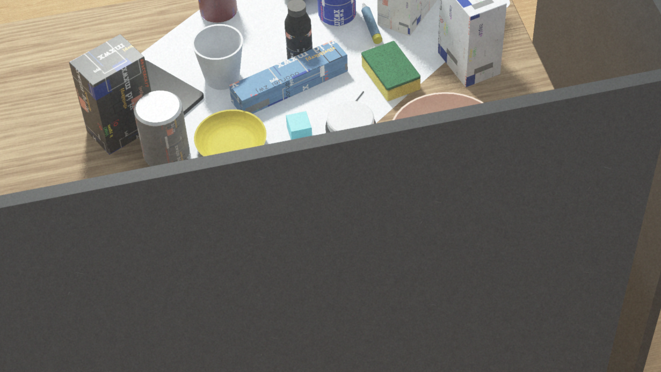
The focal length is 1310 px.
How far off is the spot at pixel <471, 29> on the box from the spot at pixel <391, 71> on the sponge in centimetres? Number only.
16

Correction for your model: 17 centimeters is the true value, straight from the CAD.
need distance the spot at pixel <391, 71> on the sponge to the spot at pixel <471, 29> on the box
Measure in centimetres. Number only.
17

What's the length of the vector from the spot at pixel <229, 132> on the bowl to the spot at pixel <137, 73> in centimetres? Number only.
19

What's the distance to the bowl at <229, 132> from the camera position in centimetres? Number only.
225

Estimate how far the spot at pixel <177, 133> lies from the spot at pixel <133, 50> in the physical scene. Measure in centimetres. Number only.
15

